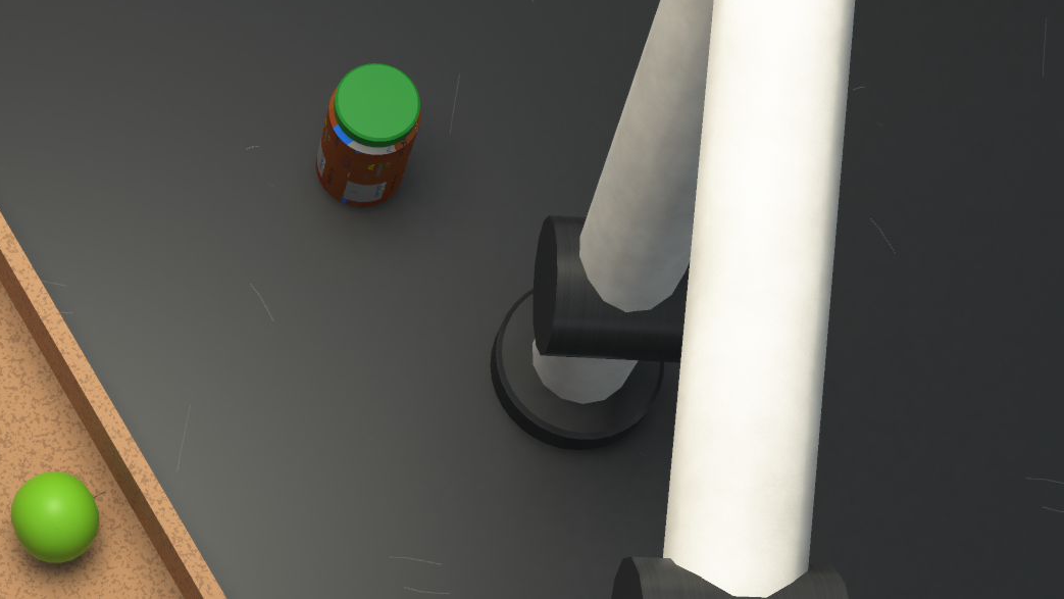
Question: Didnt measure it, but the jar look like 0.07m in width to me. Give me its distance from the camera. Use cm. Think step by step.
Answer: Physical size ~ 6.7 cm
Opposite edges: (325, 121), (411, 148)
Apparent size = sqrt((411 - 325)**2 + (148 - 121)**2) = 90 px
Focal length ~ 2600 px
Depth = focal length * physical size / apparent size = 2600 * 6.7 / 90 = 193.6 cm
